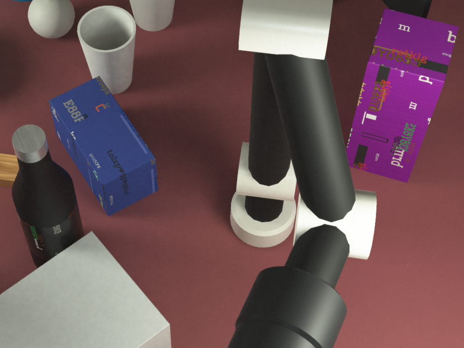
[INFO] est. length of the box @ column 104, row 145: 5.6 inches
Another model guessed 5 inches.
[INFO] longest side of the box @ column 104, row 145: 5.6 inches
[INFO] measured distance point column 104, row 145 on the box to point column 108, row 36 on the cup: 6.5 inches
